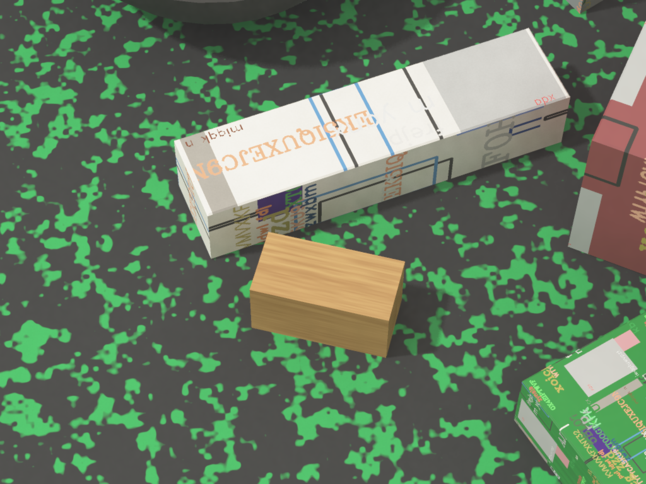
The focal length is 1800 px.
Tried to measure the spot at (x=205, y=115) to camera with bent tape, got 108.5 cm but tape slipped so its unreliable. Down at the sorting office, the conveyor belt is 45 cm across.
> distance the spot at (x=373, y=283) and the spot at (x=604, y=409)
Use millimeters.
114
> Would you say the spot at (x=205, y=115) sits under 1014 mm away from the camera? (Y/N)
Y
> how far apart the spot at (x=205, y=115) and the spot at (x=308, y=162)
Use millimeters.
82
